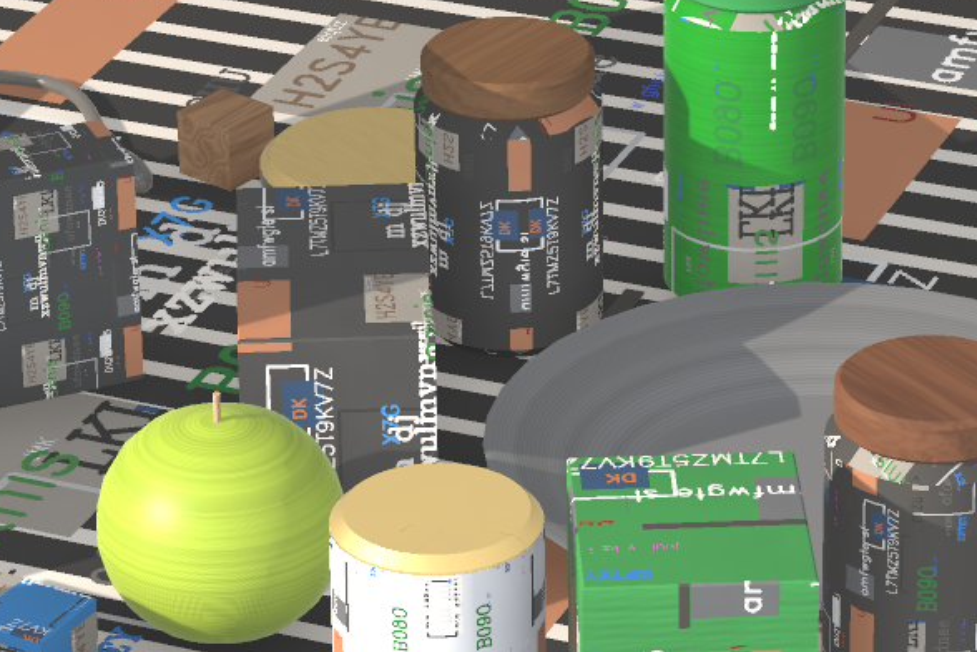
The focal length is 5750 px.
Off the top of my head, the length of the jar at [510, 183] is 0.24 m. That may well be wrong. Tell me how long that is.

About 0.12 m

